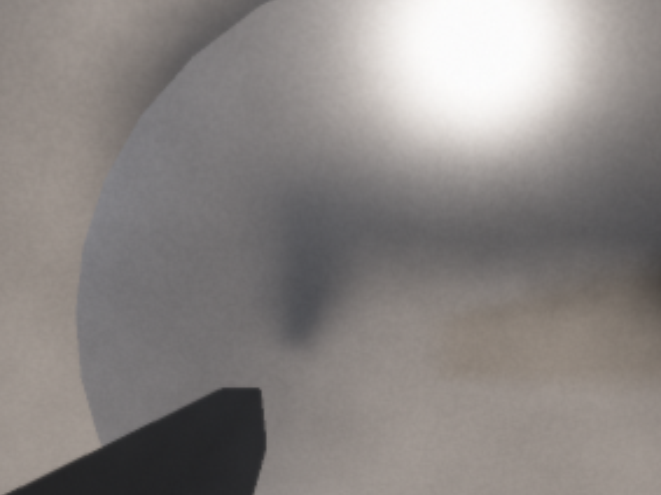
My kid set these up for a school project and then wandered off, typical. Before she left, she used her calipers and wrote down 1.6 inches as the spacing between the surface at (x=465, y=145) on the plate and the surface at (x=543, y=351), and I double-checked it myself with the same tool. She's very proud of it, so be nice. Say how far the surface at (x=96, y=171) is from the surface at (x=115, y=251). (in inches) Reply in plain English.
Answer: It comes to 0.6 inches.
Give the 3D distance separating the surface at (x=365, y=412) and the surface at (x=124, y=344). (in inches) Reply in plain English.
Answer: I get 1.8 inches.
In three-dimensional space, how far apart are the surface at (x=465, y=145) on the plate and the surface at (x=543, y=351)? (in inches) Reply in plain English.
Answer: 1.6 inches
